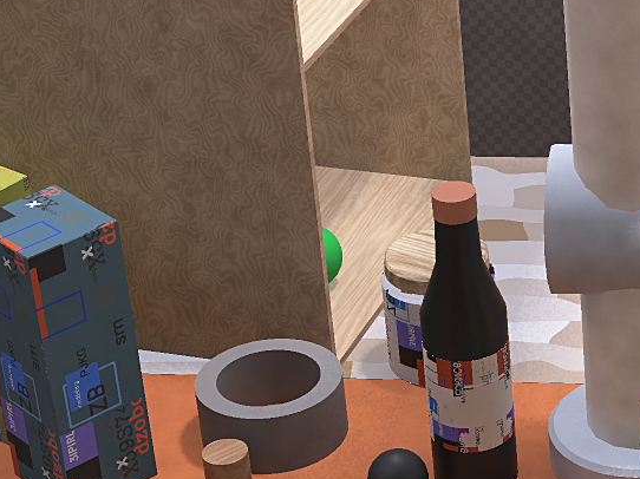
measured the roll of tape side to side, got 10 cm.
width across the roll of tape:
10 cm
